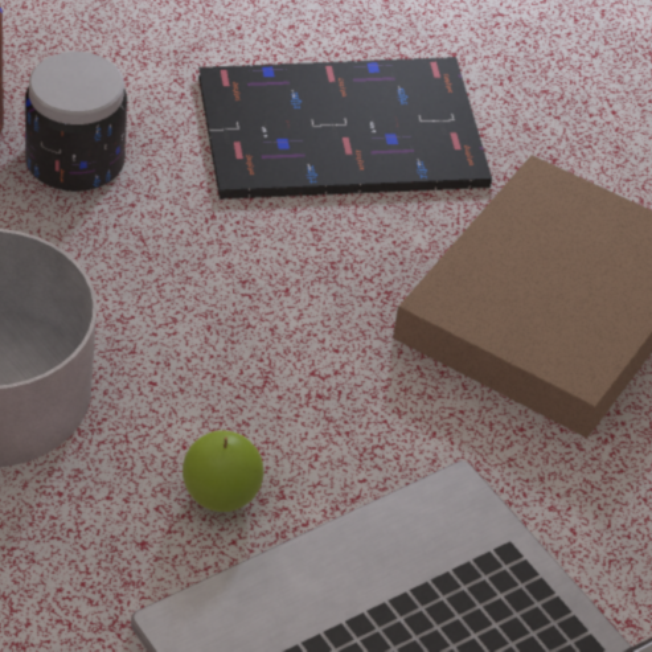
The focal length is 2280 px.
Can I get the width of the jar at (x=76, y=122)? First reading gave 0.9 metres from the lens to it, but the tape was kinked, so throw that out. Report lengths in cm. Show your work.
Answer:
Distance from the camera ≈ 194.0 cm
Edge pixels: (25, 121), (126, 121)
Apparent size = 126 - 25 = 101 px
Actual size = distance from the camera * apparent size / focal length = 194.0 * 101 / 2280 = 8.6 cm
